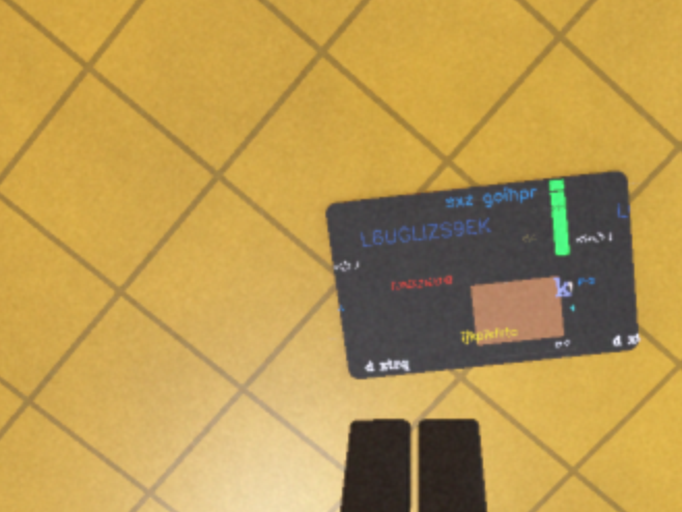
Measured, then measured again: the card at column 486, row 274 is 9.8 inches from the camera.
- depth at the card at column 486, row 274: 9.8 inches
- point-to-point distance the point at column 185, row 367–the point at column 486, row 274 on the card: 3.6 inches
